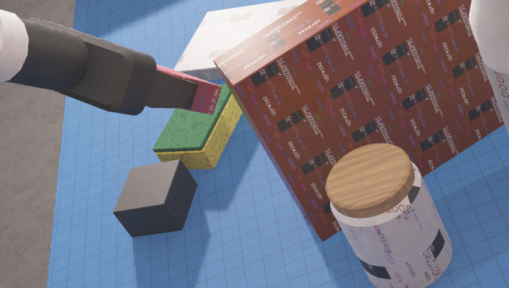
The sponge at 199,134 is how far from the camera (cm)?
103.2 cm.

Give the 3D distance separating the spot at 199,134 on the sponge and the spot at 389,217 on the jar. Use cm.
35 cm.

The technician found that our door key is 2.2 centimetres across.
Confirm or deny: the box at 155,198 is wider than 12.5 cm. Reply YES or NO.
NO.

